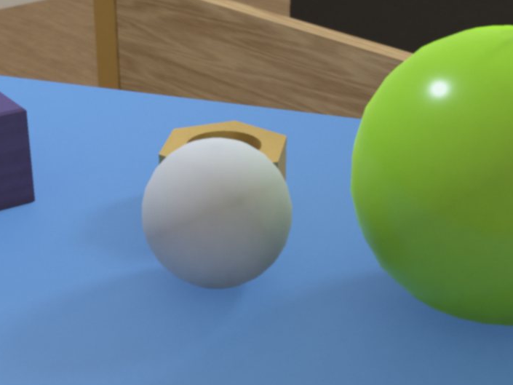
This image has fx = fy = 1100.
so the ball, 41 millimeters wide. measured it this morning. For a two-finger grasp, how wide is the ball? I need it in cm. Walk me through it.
Actual size ≈ 4.1 cm (from the question)
Answer: 4.1 cm
